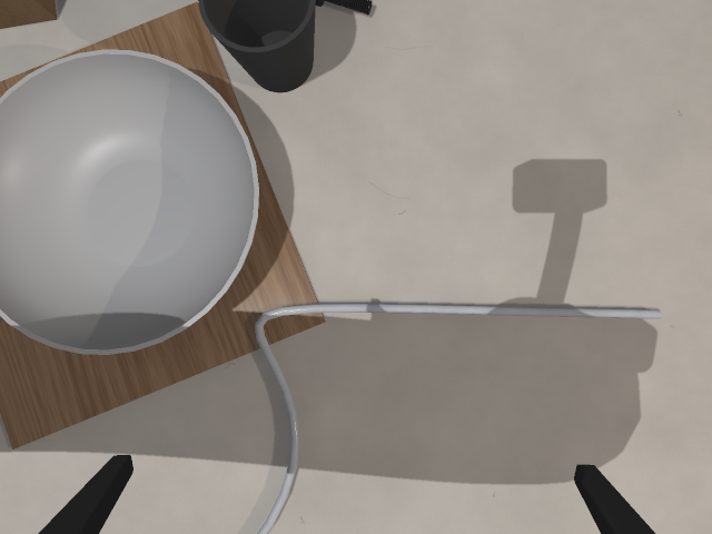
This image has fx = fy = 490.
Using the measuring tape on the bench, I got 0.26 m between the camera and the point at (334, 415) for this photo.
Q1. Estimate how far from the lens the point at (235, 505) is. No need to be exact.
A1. The depth is 0.26 m.

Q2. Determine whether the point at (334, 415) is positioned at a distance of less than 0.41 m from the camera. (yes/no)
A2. Yes.

